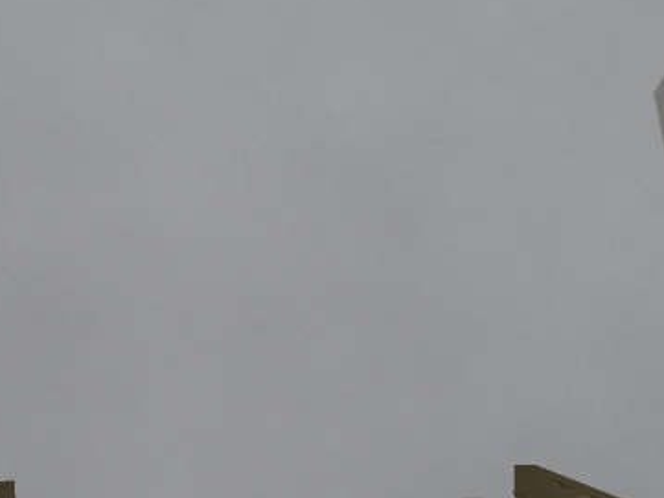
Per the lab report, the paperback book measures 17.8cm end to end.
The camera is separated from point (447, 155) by 12.4cm.
